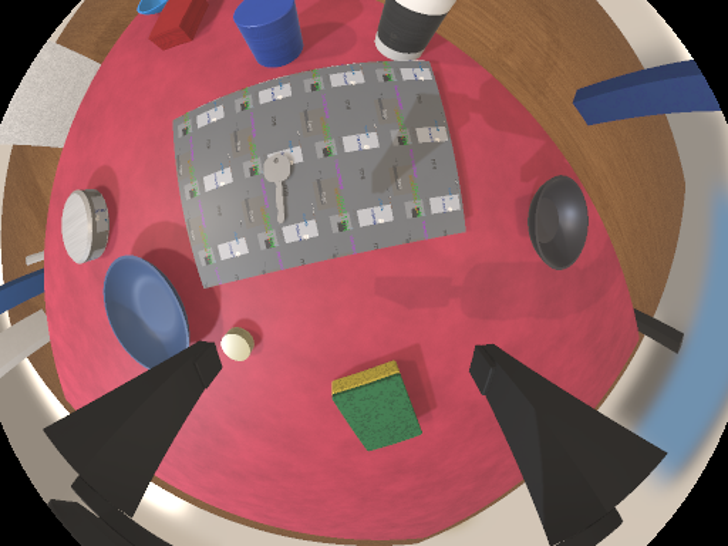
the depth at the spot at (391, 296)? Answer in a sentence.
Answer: The depth of the spot at (391, 296) is 220 mm.
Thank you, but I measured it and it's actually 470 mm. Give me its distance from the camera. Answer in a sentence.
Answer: The camera sees the spot at (391, 296) at a depth of 470 mm.
